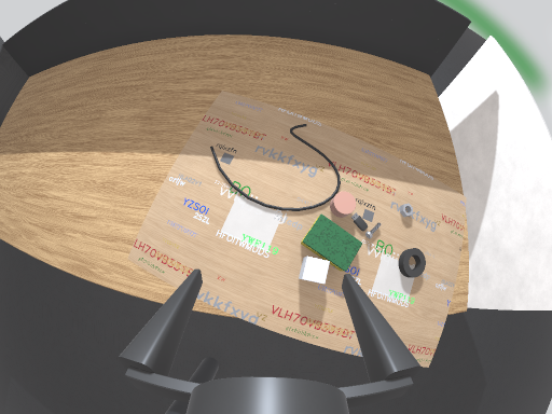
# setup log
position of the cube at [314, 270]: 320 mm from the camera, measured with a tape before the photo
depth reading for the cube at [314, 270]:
320 mm
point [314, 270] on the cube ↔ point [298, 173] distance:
169 mm
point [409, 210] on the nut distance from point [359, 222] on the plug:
112 mm
